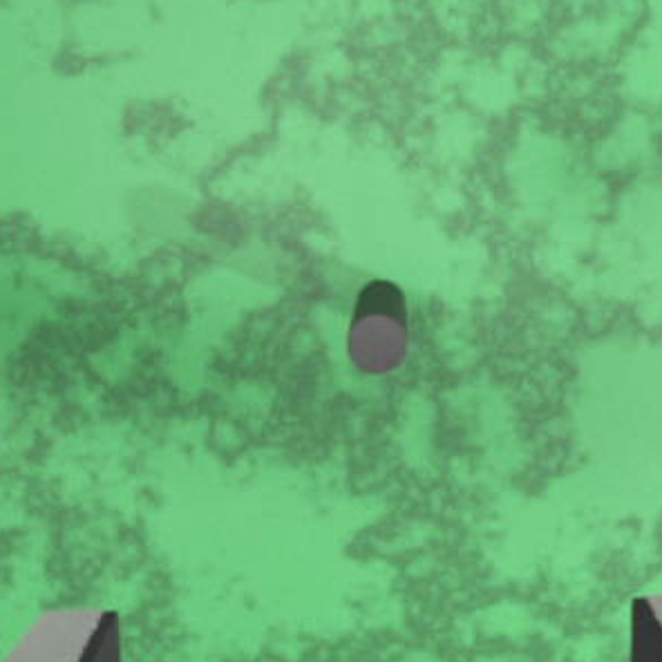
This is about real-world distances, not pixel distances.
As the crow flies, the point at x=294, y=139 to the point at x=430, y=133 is 6 cm.
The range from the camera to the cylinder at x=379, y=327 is 33 cm.
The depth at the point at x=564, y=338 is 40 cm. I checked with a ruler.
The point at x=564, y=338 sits 40 cm from the camera.
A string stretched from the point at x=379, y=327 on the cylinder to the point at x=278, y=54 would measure 14 cm.
